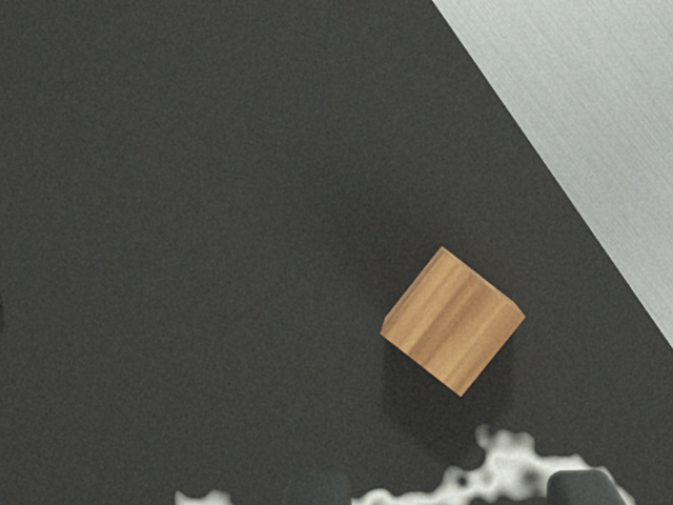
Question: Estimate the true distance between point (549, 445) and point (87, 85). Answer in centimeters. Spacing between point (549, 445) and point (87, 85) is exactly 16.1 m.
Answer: It looks closer to 16.1 centimeters, so I'd double-check that 16.1 m.

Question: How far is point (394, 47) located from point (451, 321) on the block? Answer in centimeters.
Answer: 7.6 centimeters

